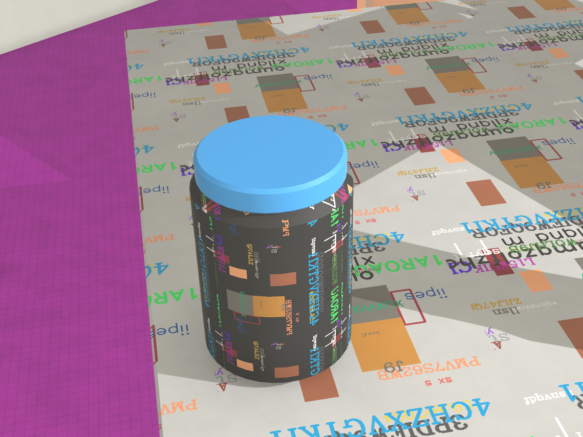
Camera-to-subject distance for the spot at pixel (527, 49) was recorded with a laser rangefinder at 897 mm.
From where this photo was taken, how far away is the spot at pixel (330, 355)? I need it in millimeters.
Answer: 518 mm
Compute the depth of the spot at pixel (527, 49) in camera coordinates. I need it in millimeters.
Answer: 897 mm
